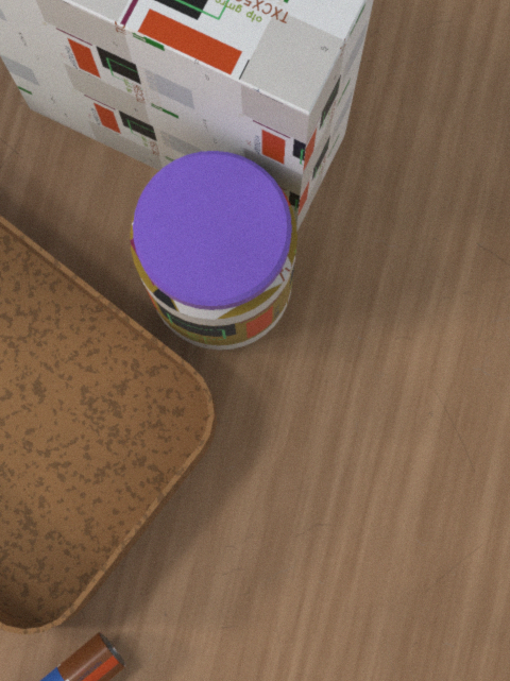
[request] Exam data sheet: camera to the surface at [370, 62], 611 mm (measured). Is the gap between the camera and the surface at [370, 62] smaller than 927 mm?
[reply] Yes
